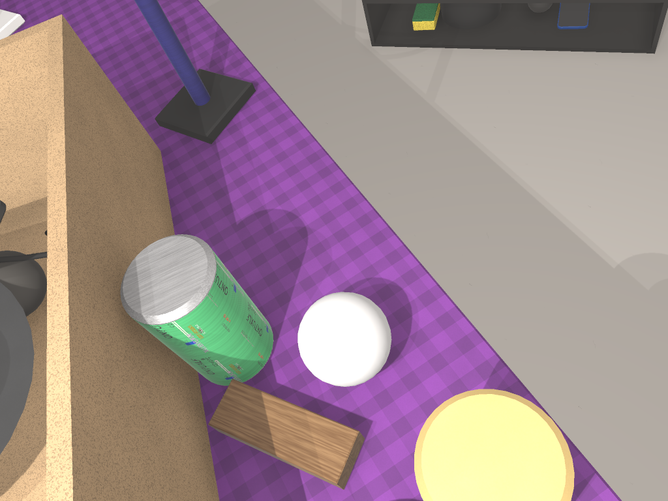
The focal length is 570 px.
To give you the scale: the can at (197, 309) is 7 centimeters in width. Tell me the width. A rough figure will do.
It's 7 centimeters, as stated.

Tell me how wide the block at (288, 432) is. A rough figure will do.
4 centimeters

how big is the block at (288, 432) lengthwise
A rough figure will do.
12 centimeters.

